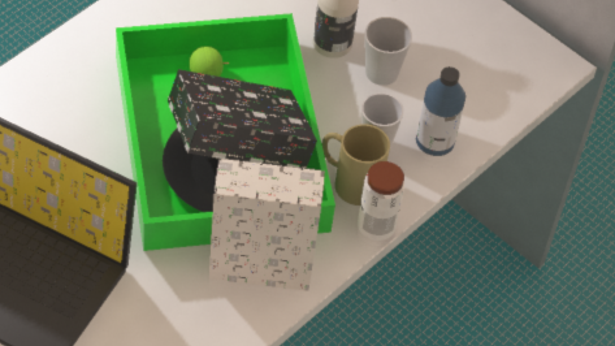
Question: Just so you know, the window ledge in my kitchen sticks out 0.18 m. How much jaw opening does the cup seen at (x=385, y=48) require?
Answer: Close to 0.07 m.

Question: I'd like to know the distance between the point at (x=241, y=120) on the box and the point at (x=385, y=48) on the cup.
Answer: Roughly 0.39 m in a straight line.

